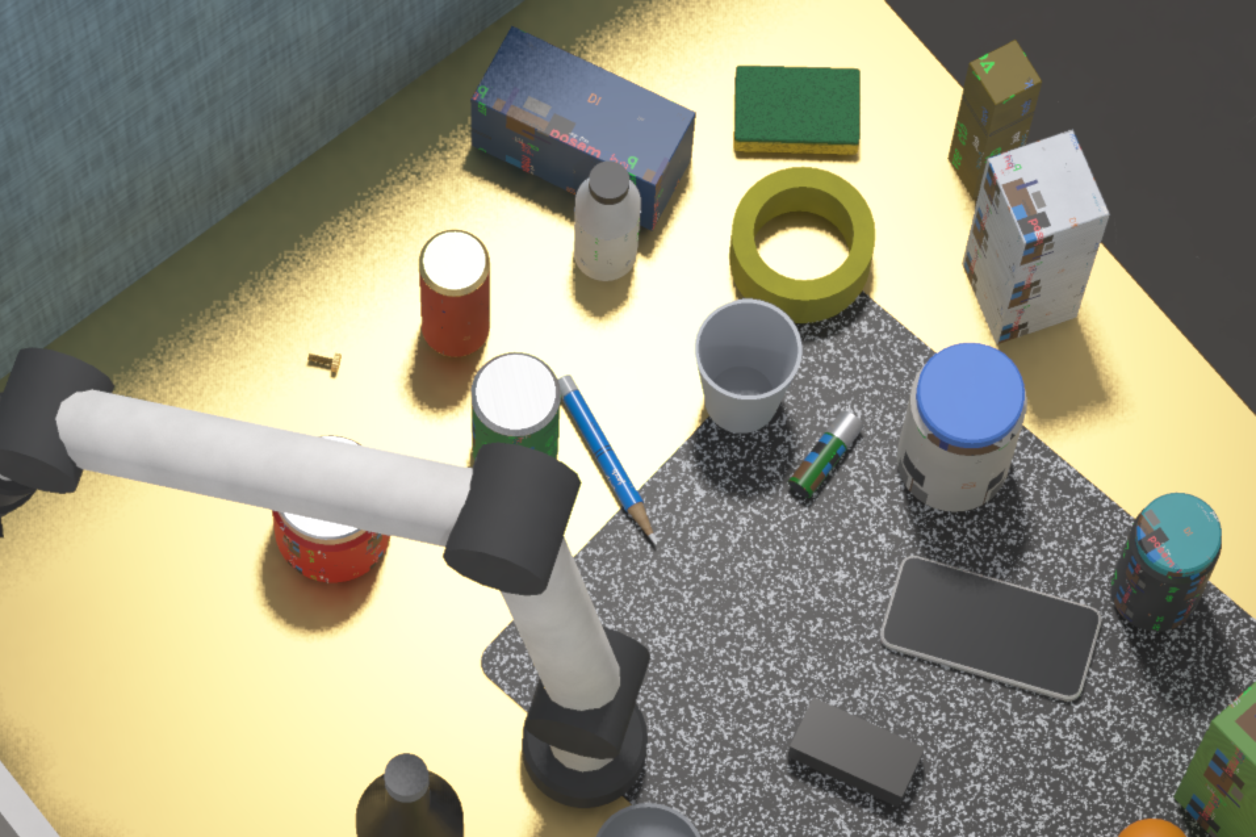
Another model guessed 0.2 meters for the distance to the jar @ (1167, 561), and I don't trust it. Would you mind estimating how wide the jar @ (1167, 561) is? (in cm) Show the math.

Distance from the camera ≈ 340.5 cm
Edges: (1126, 543), (1208, 580)
Span in the image = √((1208 - 1126)² + (580 - 543)²) = 90 px
Focal length ≈ 4710 px
True span = distance from the camera · span in the image / focal length = 340.5 · 90 / 4710 = 6.5 cm
